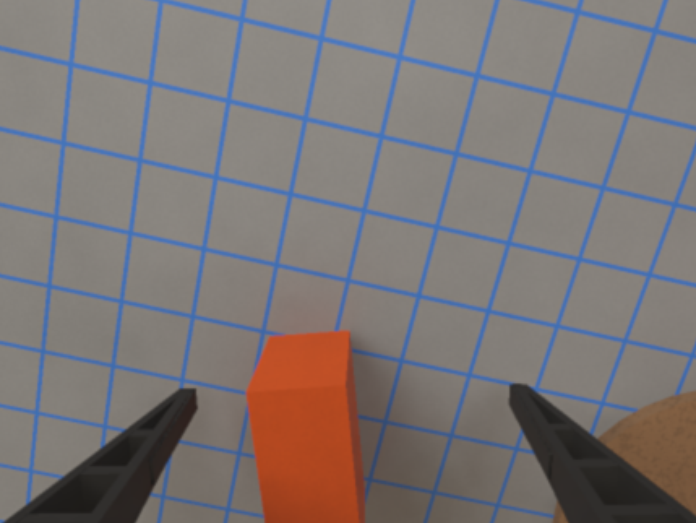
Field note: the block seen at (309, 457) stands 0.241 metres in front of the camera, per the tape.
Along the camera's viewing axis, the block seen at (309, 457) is 0.241 metres out.
